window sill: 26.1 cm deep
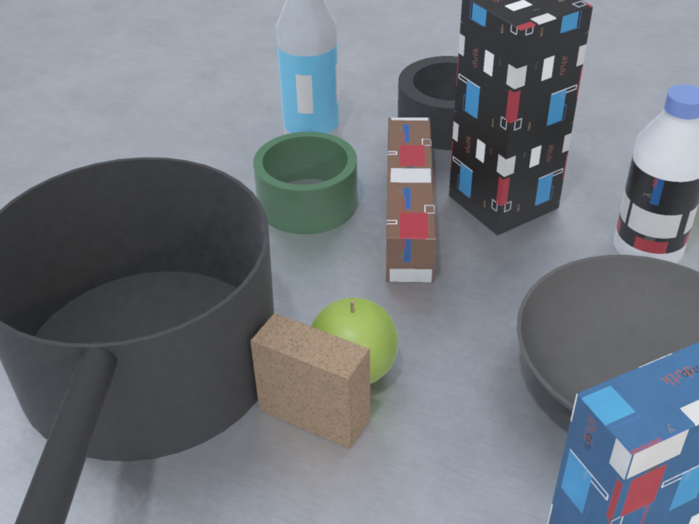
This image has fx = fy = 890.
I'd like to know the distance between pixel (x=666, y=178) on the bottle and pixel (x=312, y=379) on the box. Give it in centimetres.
About 32.4 cm.
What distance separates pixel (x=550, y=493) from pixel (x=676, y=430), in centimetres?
About 20.5 cm.
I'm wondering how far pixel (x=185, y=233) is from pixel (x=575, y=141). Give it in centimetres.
About 41.1 cm.
